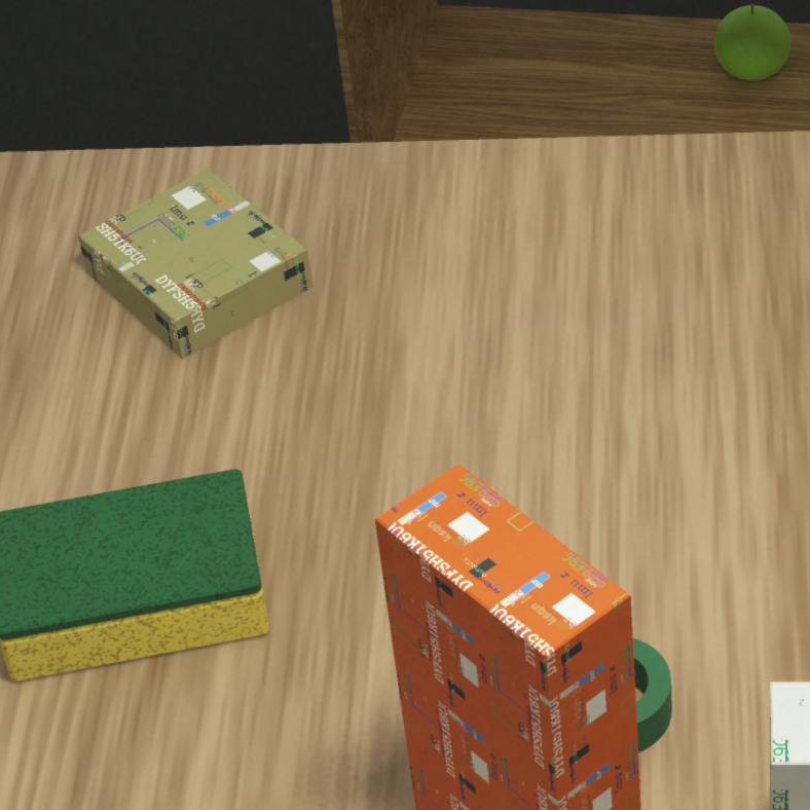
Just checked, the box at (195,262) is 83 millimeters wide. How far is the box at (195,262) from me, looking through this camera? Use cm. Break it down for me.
Real size ~ 8.3 cm (your figure)
Edge pixels: (120, 302), (270, 220)
Size in the image = sqrt((270 - 120)**2 + (302 - 220)**2) = 171 px
Focal length ~ 2680 px
Depth = focal length * real size / size in the image = 2680 * 8.3 / 171 = 130.1 cm
